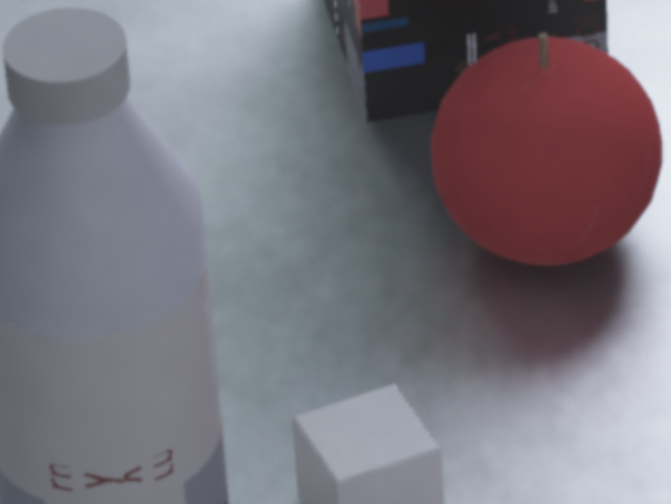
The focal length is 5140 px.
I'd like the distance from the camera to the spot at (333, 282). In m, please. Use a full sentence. The spot at (333, 282) has a depth from the camera of 1.43 m.
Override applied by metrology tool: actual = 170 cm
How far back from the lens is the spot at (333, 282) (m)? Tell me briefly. The depth at the spot at (333, 282) is 1.7 m.
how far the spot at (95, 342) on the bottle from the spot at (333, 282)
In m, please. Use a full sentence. The Euclidean distance from the spot at (95, 342) on the bottle to the spot at (333, 282) measures 0.21 m.
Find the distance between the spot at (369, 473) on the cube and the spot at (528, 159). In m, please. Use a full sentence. The 3D distance between the spot at (369, 473) on the cube and the spot at (528, 159) comes to 0.14 m.
